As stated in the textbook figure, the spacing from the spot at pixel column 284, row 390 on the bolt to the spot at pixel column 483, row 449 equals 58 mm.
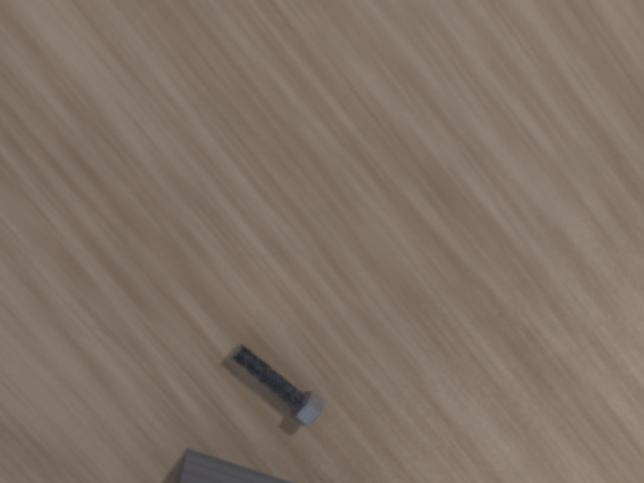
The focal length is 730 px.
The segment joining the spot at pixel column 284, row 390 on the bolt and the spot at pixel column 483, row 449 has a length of 58 mm.
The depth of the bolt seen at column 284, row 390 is 185 mm.
